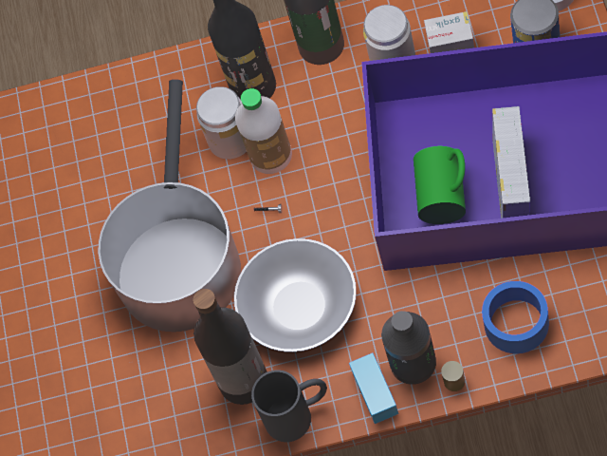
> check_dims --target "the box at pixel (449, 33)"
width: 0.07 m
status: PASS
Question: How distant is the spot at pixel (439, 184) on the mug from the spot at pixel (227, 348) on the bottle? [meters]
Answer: 0.45 m

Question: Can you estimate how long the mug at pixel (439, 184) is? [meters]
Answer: 0.12 m

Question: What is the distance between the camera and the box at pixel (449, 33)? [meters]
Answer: 3.09 m

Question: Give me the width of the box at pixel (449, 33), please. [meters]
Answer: 0.07 m

